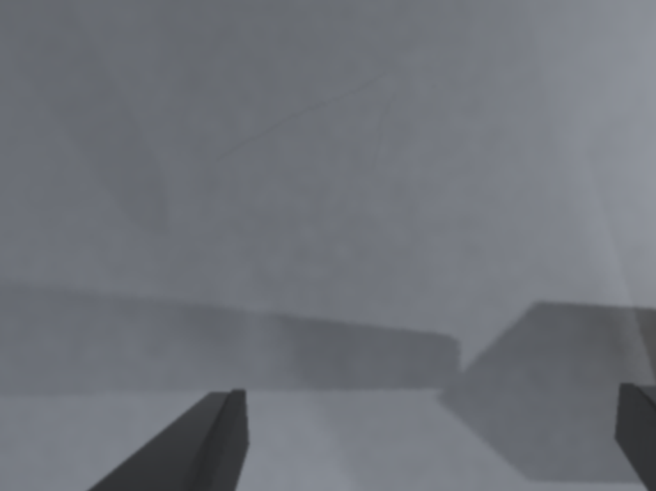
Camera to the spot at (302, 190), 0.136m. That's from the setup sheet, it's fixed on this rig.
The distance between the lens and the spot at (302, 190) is 0.136m.
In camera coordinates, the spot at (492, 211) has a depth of 0.135m.
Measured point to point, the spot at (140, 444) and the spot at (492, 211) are 0.08m apart.
